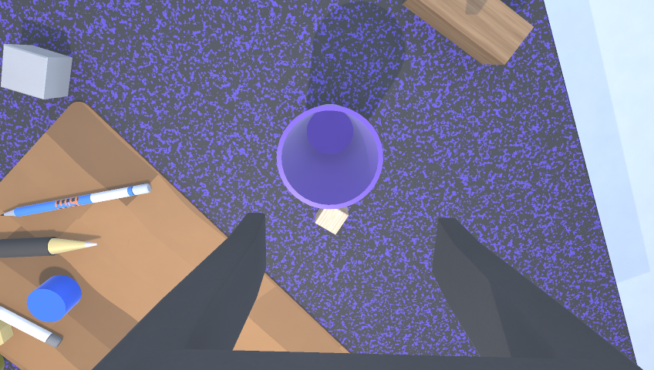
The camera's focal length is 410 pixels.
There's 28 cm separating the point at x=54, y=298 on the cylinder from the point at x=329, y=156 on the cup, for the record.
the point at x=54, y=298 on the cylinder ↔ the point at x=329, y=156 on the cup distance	28 cm
